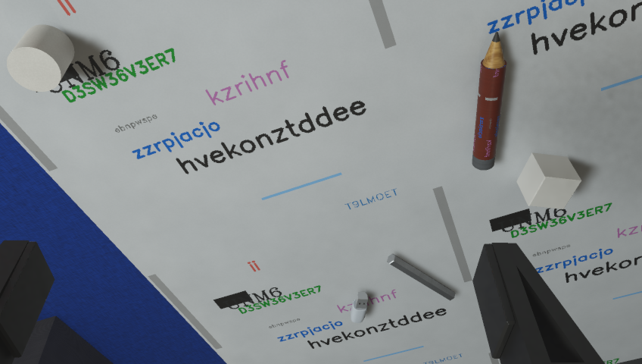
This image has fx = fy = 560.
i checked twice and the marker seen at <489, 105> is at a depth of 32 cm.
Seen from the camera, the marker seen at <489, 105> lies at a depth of 32 cm.
